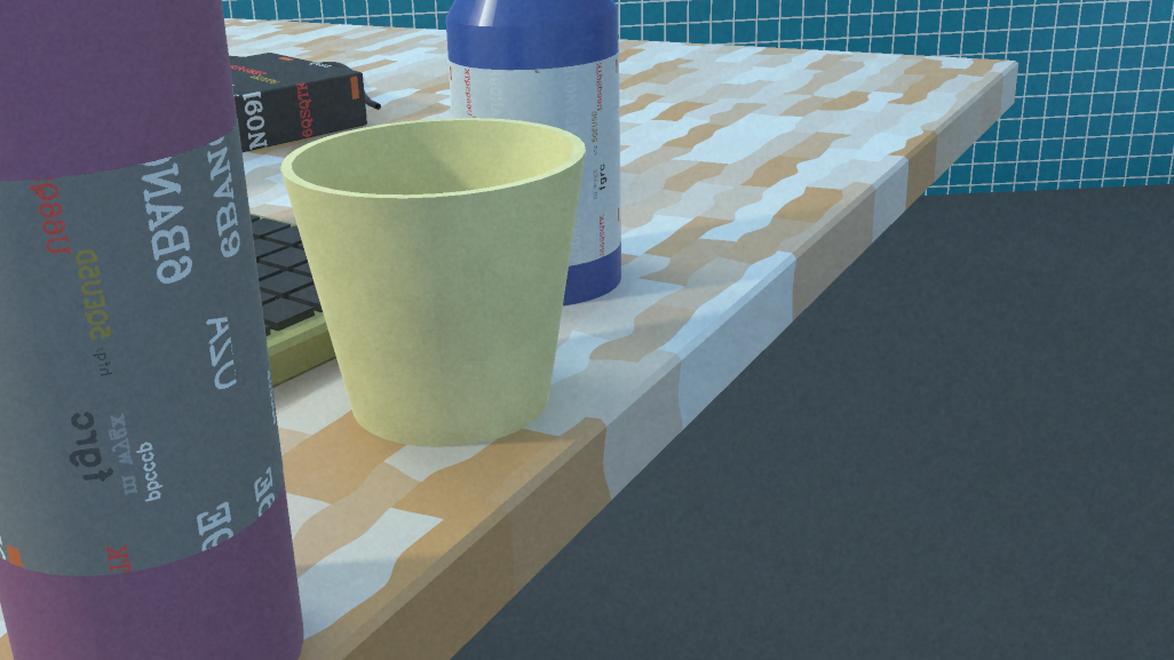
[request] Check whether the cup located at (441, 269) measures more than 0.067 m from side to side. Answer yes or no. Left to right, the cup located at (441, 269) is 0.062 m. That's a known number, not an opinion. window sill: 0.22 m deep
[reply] No.
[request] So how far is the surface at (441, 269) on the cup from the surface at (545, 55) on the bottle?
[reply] 0.108 m.
